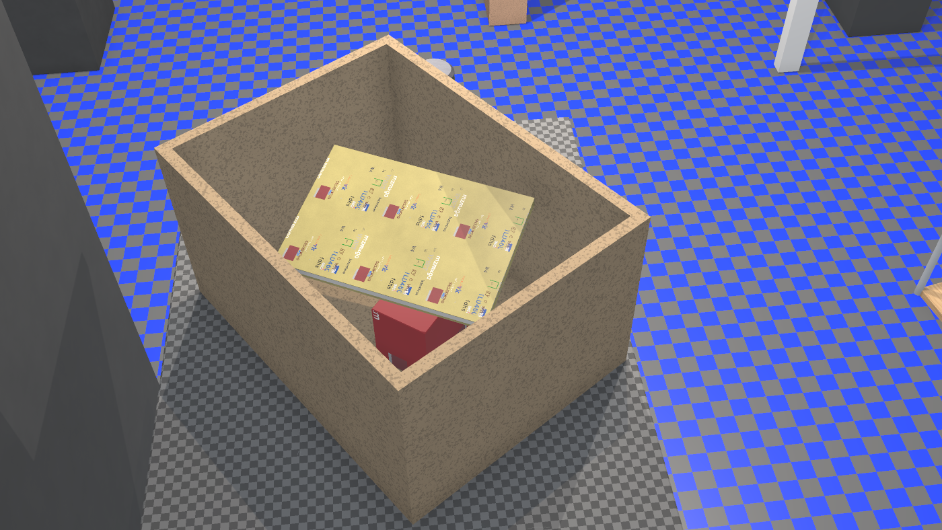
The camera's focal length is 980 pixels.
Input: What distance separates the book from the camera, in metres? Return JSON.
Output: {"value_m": 0.983}
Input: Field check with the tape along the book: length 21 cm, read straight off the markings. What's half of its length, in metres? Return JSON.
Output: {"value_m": 0.105}
